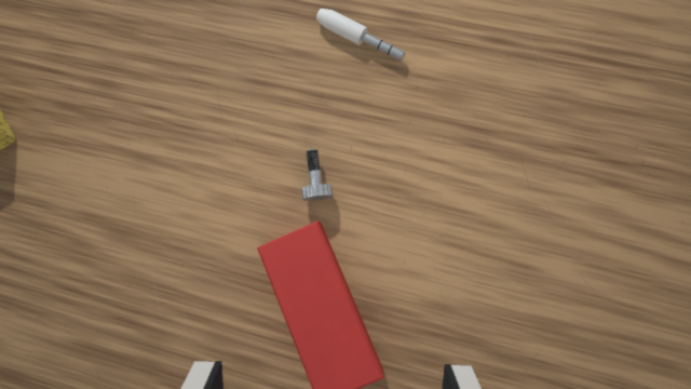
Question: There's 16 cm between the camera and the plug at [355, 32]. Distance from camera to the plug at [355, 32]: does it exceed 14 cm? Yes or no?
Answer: yes

